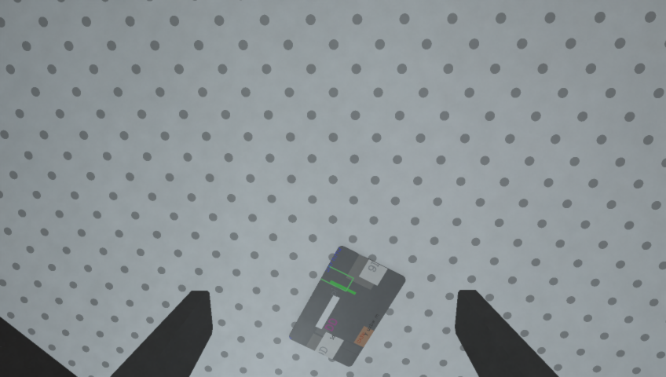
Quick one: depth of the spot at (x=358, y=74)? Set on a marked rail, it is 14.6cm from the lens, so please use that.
14.6cm

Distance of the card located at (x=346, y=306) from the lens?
17.2cm

